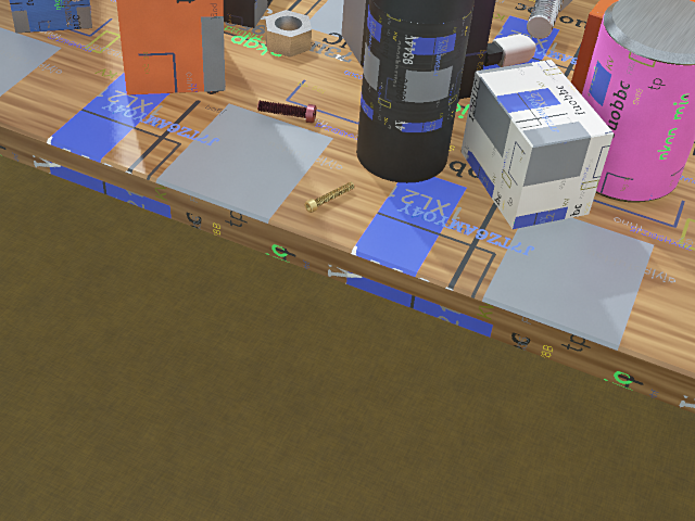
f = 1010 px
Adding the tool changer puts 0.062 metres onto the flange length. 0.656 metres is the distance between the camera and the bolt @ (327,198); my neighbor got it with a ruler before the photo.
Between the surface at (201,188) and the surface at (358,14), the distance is 0.198 metres.
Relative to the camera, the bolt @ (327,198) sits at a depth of 0.656 metres.
